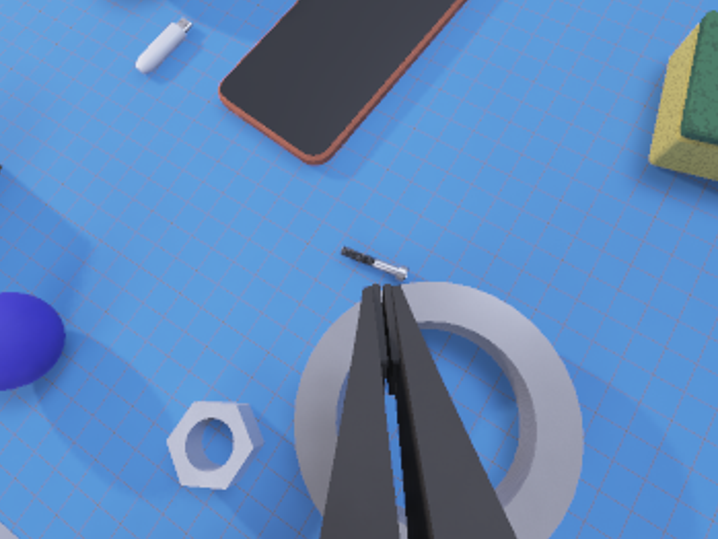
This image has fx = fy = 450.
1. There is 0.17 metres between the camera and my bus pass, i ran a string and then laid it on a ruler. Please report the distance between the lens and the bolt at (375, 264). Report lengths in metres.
Around 0.21 m
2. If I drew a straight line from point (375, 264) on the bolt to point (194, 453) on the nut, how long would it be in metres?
Around 0.113 m
